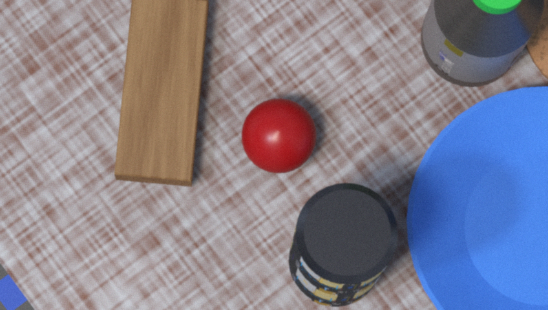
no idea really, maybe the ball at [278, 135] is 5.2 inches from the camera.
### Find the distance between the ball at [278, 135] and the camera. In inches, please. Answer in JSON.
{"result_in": 50.2}

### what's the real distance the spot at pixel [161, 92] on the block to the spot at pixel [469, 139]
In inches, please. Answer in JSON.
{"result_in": 7}

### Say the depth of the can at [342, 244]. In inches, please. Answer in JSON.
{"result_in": 46.2}

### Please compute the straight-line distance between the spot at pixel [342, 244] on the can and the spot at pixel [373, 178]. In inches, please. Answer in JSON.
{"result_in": 5.8}

